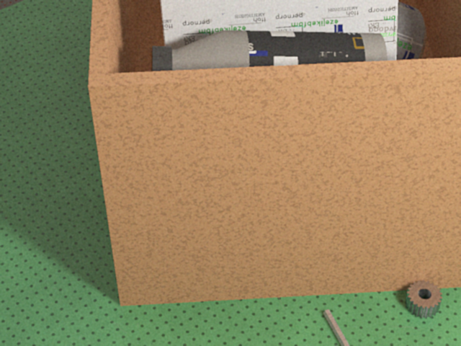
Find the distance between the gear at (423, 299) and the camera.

73cm

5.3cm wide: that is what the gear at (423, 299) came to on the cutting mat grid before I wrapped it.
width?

5.3cm

